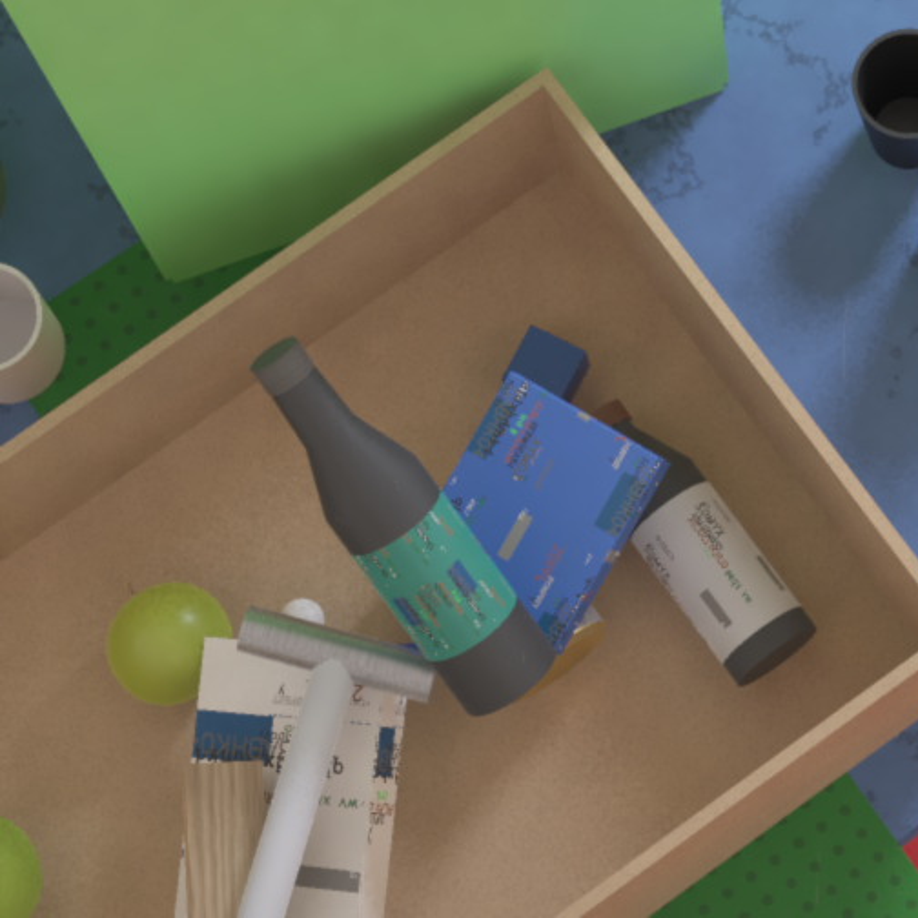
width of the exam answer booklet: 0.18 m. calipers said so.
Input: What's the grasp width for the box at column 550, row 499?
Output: 0.11 m or so.
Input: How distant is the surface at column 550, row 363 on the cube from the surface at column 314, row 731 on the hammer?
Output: I'd say 0.28 m.
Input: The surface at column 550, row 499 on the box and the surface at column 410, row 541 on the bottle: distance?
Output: It's about 0.13 m.
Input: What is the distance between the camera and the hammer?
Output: It's 2.56 m away.
